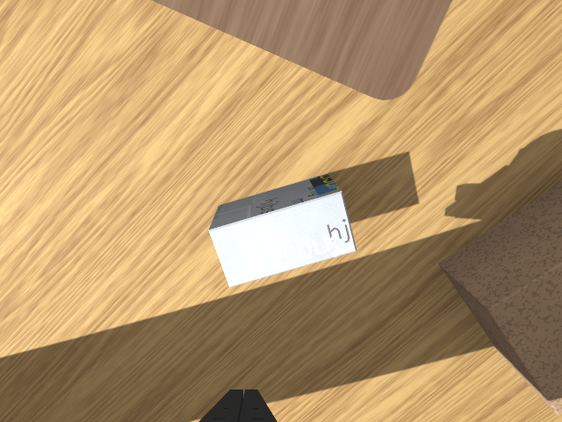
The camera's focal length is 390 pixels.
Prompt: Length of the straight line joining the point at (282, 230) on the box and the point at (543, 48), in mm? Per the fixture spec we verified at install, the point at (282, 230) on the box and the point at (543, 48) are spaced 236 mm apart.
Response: I get 236 mm.

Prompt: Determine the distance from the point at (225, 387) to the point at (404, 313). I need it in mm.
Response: I get 175 mm.

